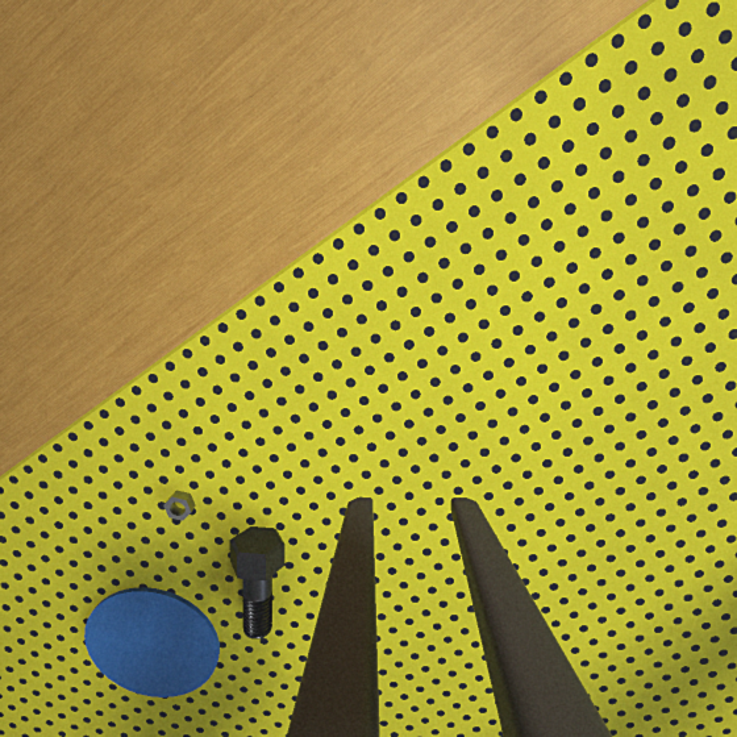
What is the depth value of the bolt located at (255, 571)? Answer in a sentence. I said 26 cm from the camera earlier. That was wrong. Seen from the camera, the bolt located at (255, 571) lies at a depth of 33.6 cm.
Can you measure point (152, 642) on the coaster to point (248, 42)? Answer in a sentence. The straight-line distance between point (152, 642) on the coaster and point (248, 42) is 96.1 cm.
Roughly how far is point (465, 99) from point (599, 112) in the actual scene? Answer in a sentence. The distance from point (465, 99) to point (599, 112) is 78.2 cm.
